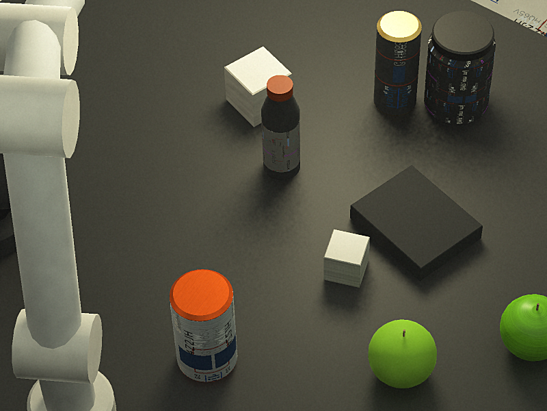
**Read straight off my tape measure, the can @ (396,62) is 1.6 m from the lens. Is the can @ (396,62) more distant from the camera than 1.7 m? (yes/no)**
No

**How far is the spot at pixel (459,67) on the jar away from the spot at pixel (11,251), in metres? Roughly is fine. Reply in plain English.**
Straight line: 0.5 m.

